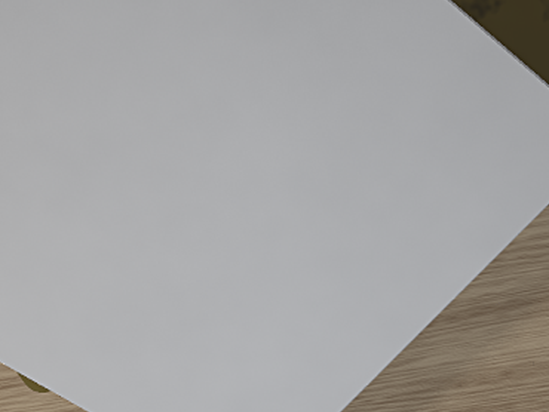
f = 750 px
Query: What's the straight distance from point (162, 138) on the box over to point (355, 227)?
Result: 0.084 metres
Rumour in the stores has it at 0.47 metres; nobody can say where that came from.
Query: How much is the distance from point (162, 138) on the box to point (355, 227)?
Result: 0.084 metres
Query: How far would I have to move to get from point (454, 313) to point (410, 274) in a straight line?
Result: 0.082 metres
